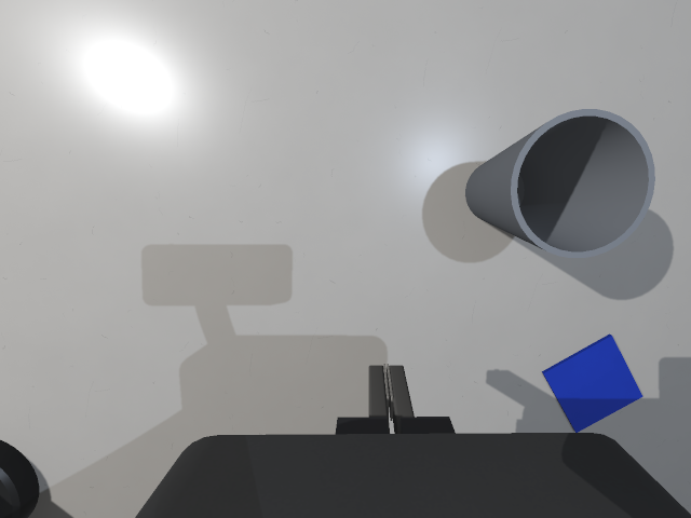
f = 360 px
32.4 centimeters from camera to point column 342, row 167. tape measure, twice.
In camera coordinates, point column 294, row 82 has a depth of 31.5 centimeters.
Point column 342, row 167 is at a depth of 32.4 centimeters.
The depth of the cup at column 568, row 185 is 25.1 centimeters.
